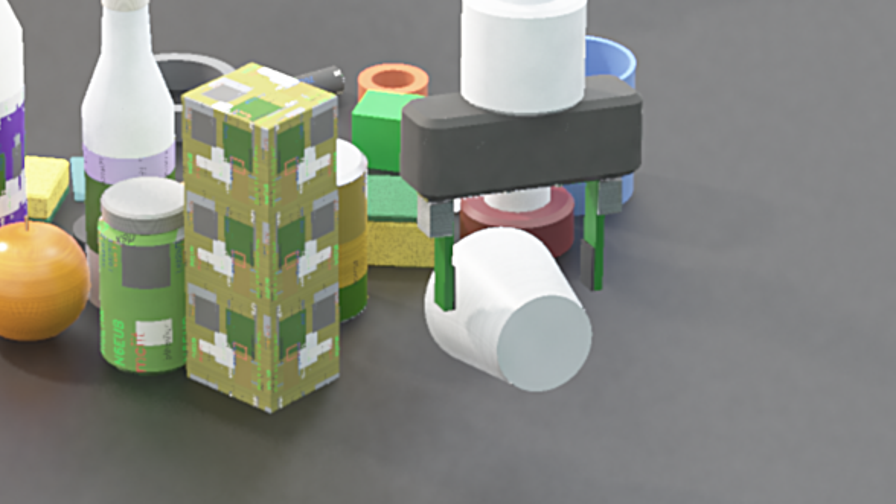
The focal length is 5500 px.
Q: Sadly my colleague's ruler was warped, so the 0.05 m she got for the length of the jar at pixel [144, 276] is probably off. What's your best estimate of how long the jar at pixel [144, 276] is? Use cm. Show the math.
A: Distance ≈ 356.2 cm
Edge pixels: (140, 178), (144, 375)
Span in the image = √((144 - 140)² + (375 - 178)²) = 197 px
Actual span = distance · span in the image / focal length = 356.2 · 197 / 5500 = 12.8 cm
